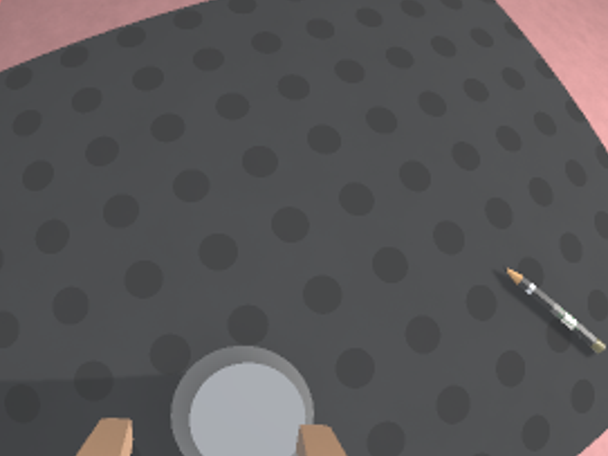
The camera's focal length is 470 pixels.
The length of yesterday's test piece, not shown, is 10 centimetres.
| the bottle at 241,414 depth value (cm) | 11.5 |
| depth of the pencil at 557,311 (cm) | 29.8 |
